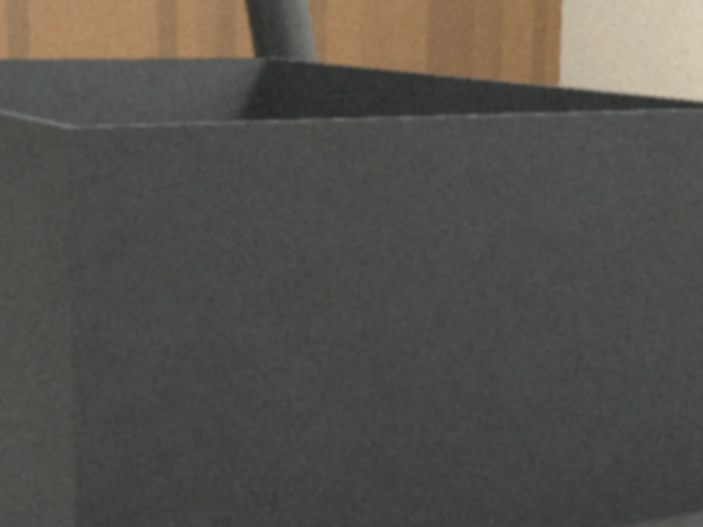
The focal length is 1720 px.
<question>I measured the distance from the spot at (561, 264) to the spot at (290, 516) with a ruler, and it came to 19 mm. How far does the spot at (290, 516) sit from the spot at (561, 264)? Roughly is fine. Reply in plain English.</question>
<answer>I think there's been a mix-up: it looks like 19 centimeters, not 19 mm.</answer>
